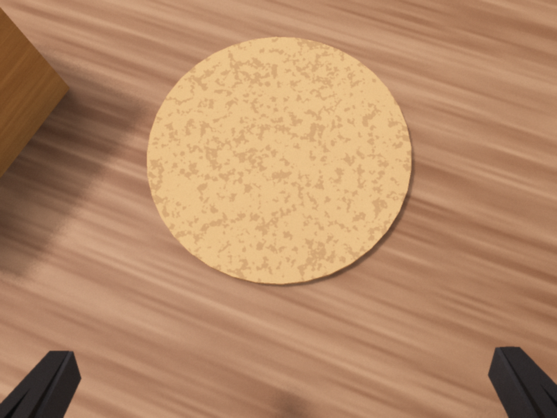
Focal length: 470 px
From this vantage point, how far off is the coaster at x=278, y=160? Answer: 17.3 centimeters
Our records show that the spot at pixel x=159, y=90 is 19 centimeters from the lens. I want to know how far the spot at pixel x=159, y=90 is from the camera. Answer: 19 centimeters
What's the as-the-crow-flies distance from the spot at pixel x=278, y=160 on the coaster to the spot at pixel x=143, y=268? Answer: 6.3 centimeters
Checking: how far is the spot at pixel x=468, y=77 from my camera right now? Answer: 18.8 centimeters
